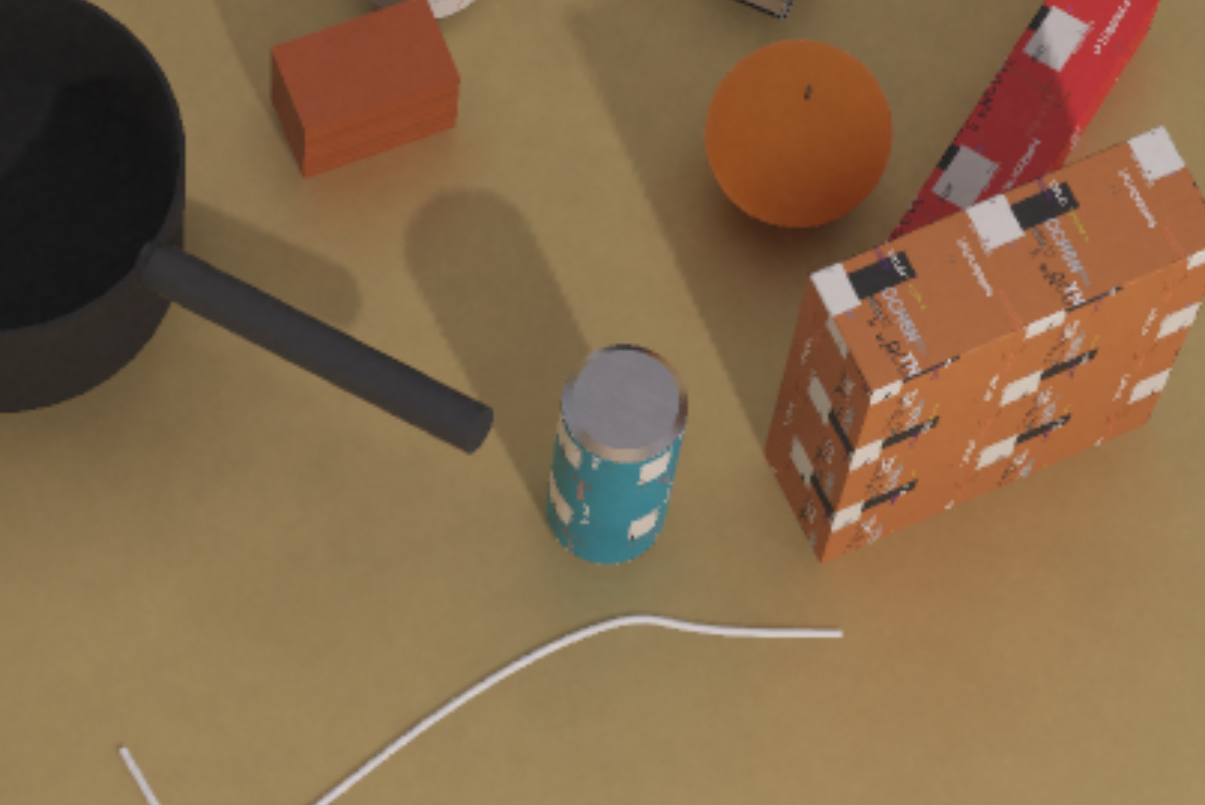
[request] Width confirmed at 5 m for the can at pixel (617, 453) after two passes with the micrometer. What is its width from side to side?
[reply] I think there's been a mix-up: it looks like 5 cm, not 5 m.
